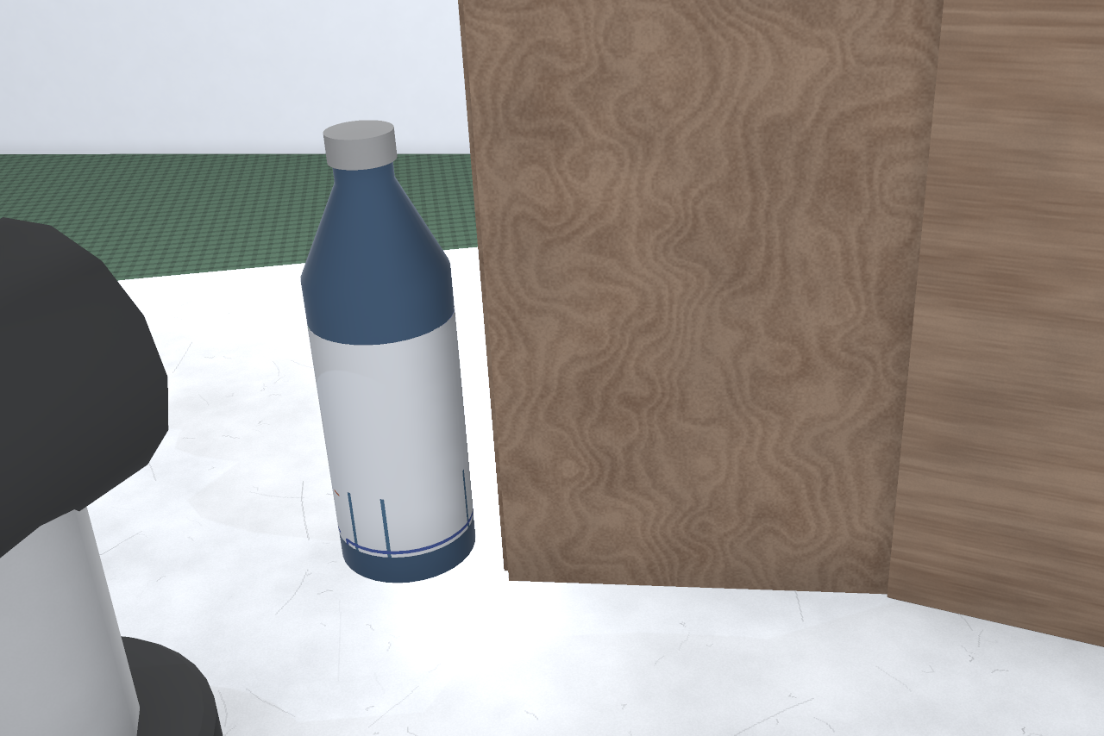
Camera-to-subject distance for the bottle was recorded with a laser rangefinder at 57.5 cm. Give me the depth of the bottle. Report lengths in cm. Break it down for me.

Distance from the camera = 57.5 cm (as stated)
So the depth is 57.5 cm.
